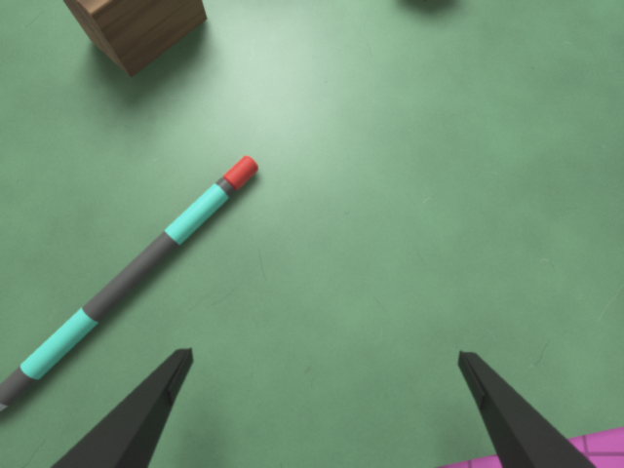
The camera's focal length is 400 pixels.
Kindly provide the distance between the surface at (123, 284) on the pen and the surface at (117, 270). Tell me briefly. It comes to 12 millimeters.
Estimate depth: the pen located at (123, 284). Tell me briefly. It's 147 millimeters away.
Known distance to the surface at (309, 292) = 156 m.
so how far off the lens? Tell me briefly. Roughly 156 millimeters. The 156 m figure must have the wrong number or unit.
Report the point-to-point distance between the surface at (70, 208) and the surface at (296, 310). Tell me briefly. Estimated: 102 millimeters.
